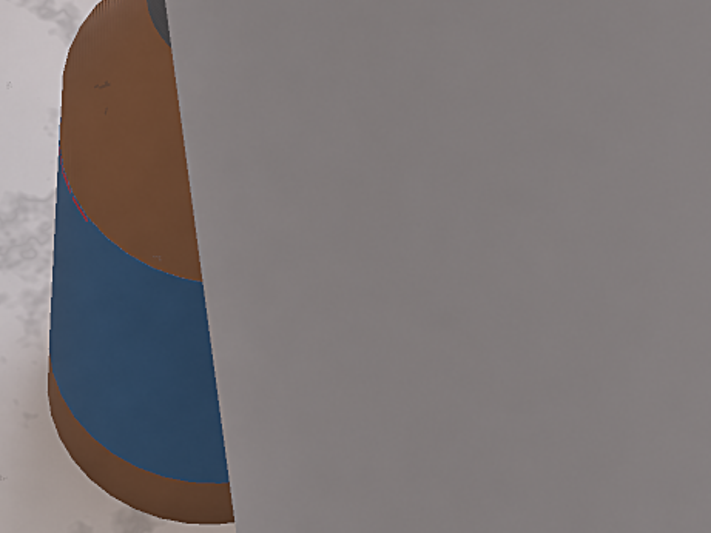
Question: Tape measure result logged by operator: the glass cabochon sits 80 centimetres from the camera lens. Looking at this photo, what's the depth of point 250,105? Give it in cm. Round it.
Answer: 55 centimetres

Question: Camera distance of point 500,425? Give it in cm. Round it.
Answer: 58 centimetres

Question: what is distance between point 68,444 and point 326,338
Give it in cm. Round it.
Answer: 38 centimetres

